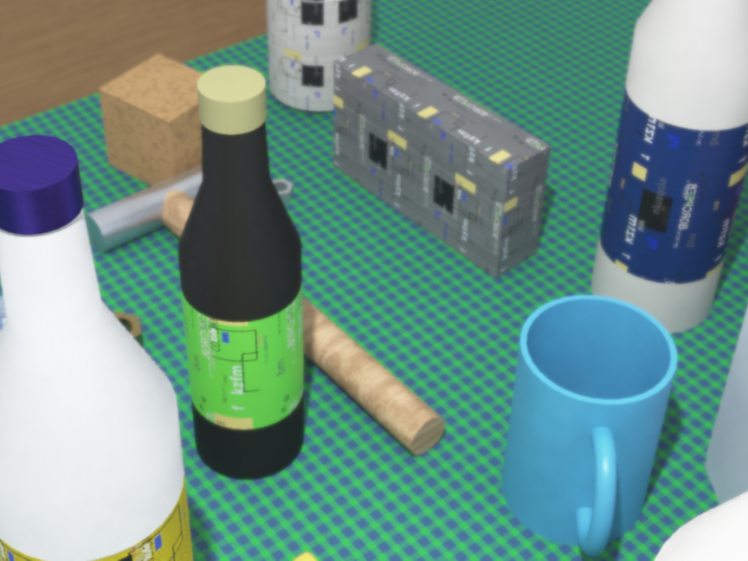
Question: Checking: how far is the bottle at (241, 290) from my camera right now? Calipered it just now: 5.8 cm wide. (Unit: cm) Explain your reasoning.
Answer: True size = 5.8 cm, as given
Edges: (180, 277), (301, 267)
Size in pixels = sqrt((301 - 180)^2 + (277 - 267)^2) = 121 px
Focal length: about 1290 px
Depth = focal length * true size / size in pixels = 1290 * 5.8 / 121 = 61.8 cm
